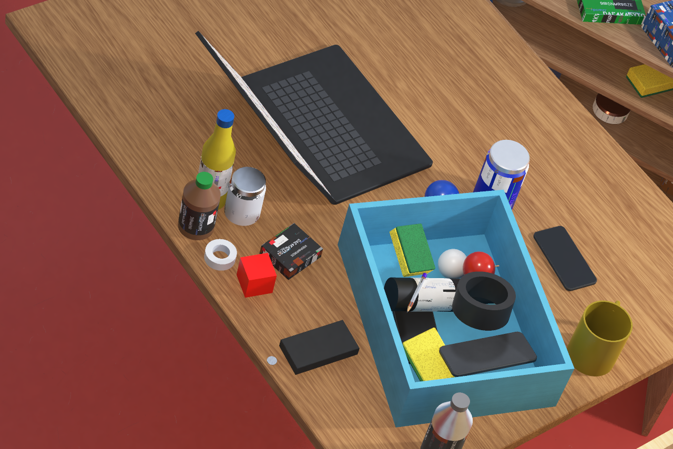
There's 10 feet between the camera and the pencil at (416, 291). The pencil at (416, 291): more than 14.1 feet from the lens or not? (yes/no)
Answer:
no
